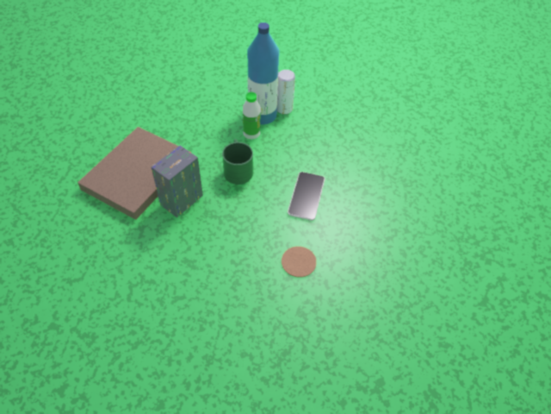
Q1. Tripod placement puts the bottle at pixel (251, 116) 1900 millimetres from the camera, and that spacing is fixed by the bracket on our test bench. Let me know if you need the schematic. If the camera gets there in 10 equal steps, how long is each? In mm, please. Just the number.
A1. 190

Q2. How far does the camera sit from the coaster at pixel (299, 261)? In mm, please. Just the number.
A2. 1660

